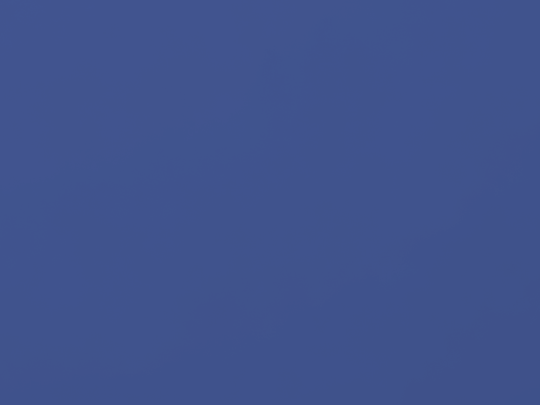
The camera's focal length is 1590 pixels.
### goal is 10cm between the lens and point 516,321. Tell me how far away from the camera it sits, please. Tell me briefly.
Close to 97.6cm.

